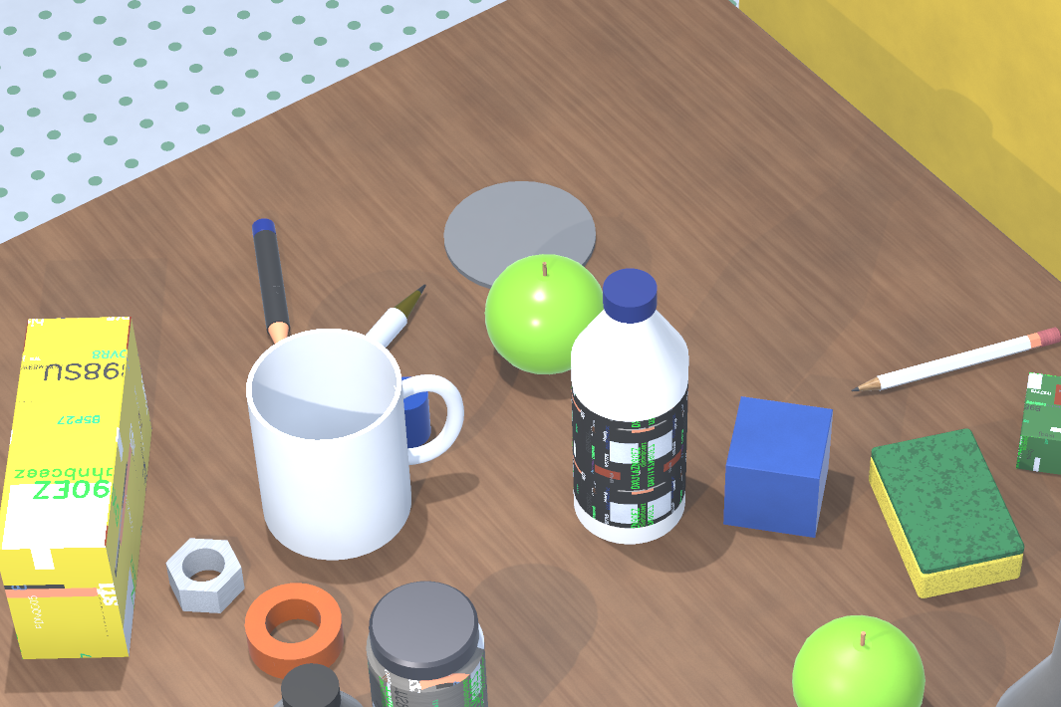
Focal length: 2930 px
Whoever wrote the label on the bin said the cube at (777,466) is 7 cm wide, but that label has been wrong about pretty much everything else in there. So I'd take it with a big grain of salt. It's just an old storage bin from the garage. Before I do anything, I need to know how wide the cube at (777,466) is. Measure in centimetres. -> 6 cm
